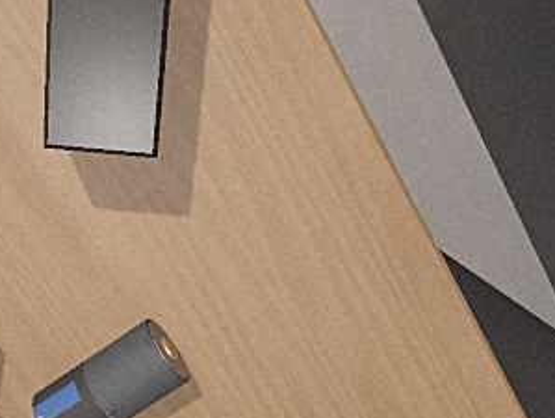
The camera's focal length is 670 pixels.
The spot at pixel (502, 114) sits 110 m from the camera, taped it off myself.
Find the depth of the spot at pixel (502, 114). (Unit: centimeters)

I think there's been a mix-up: it looks like 110.5 cm, not 110 m.

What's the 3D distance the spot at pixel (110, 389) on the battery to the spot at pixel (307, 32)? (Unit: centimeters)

about 13.2 cm

